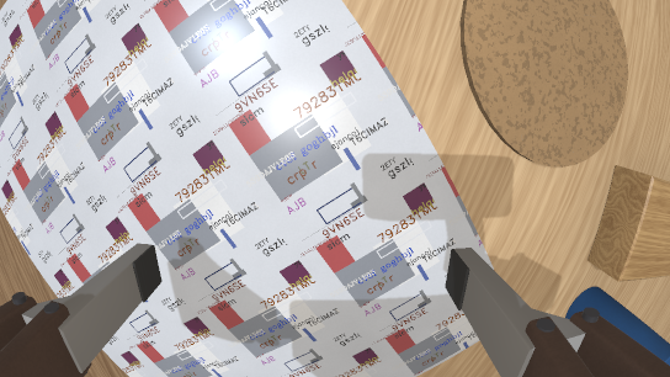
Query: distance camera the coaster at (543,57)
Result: 112 mm
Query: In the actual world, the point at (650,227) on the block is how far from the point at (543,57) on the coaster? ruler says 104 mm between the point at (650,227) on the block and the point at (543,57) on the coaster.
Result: 104 mm
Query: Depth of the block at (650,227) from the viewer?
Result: 111 mm
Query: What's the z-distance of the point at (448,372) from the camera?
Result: 157 mm
